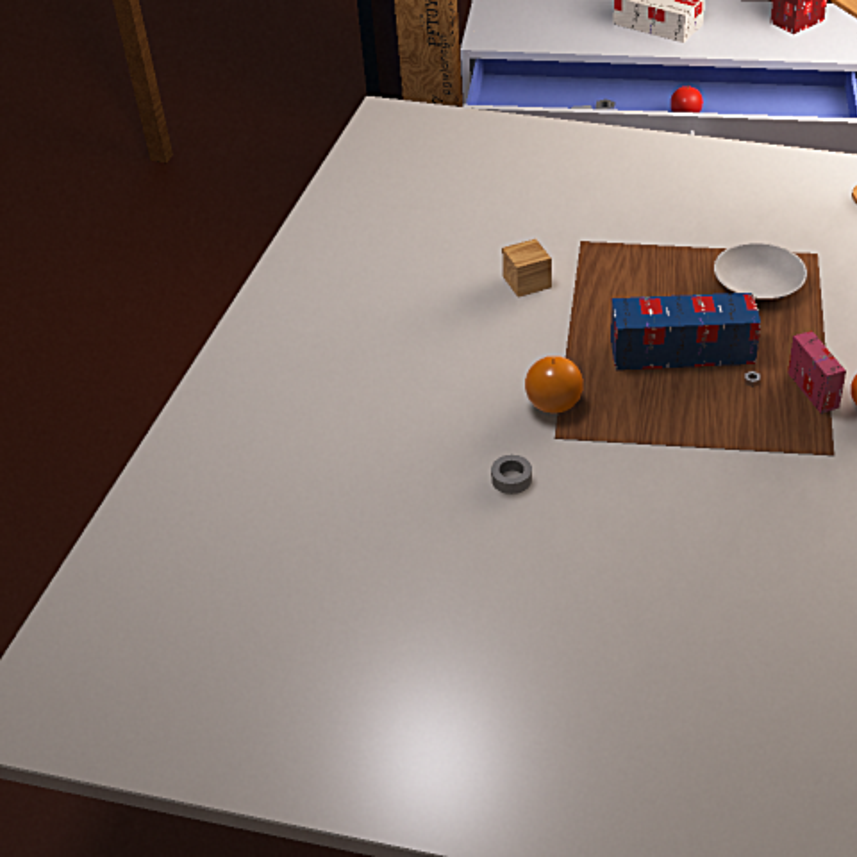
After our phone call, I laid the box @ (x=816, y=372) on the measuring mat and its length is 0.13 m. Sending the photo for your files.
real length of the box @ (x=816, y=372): 0.13 m
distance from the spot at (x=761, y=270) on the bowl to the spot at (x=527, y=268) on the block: 0.46 m
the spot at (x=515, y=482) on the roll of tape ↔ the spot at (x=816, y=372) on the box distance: 0.56 m
